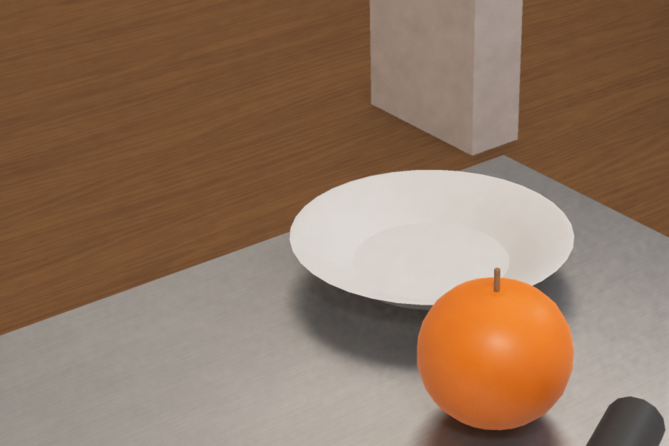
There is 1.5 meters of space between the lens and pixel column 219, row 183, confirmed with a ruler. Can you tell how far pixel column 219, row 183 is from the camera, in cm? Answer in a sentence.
Pixel column 219, row 183 is at a depth of 150 cm.
